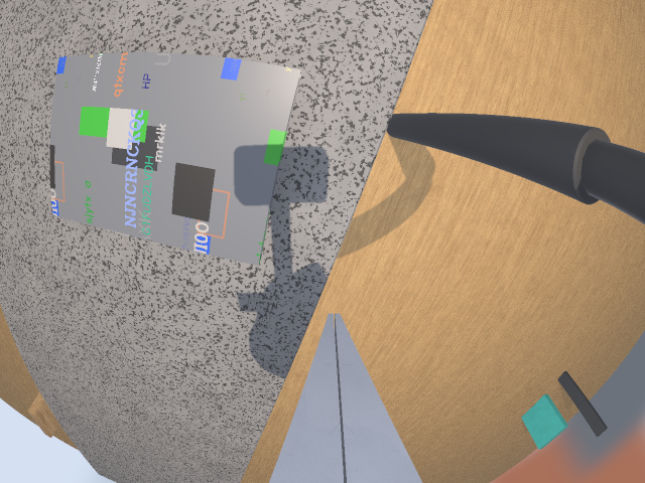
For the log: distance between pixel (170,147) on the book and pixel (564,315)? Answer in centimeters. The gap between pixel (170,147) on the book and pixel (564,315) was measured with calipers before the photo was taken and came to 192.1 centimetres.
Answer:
192.1 centimetres
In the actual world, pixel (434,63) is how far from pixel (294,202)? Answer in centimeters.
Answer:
83.6 centimetres
